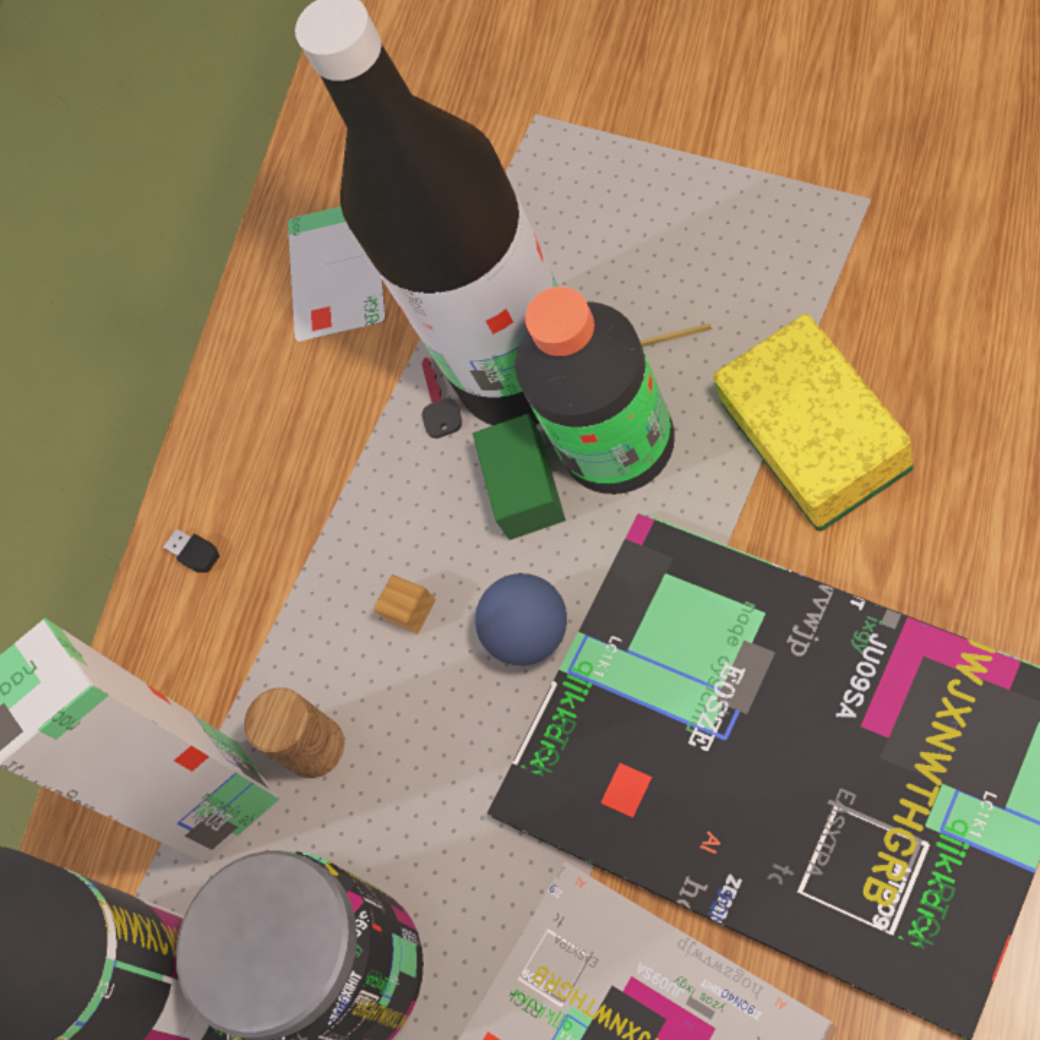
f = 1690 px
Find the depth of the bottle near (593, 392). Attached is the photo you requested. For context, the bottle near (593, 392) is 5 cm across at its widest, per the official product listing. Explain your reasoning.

True size: about 5.0 cm, as given
Opposite edges: (537, 416), (647, 361)
Size in pixels = sqrt((647 - 537)^2 + (416 - 361)^2) = 123 px
Depth = focal length * true size / size in pixels = 1690 * 5.0 / 123 = 68.7 cm
